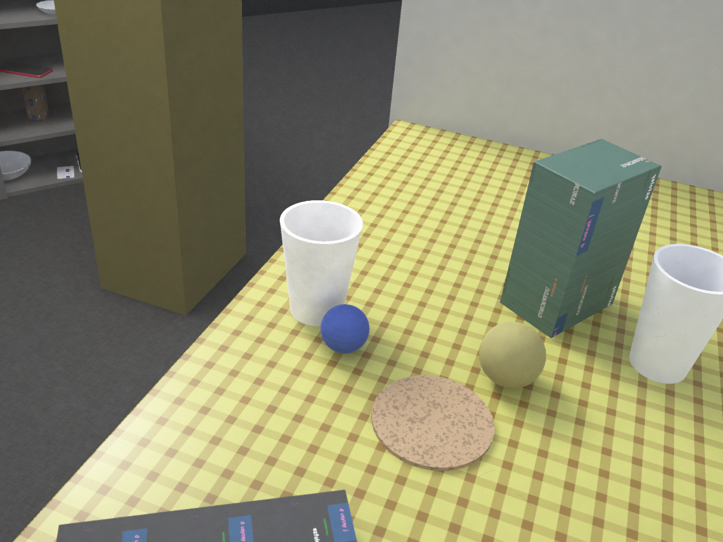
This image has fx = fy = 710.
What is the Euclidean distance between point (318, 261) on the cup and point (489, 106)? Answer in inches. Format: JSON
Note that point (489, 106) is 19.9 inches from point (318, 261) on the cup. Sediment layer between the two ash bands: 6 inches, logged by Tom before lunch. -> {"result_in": 19.9}
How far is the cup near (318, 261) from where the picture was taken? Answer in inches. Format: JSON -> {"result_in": 23.6}
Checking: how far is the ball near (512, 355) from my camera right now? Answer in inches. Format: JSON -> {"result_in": 22.4}
